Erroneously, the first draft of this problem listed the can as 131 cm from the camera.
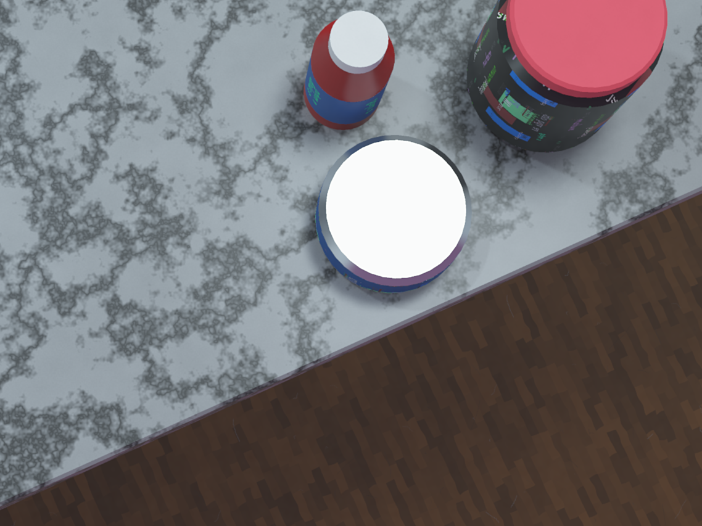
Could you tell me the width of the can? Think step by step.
Distance ~ 99.2 cm
Endpoints: (324, 179), (461, 248)
Size in pixels = sqrt((461 - 324)**2 + (248 - 179)**2) = 153 px
Focal length ~ 1810 px
Actual size = distance * size in pixels / focal length = 99.2 * 153 / 1810 = 8.4 cm
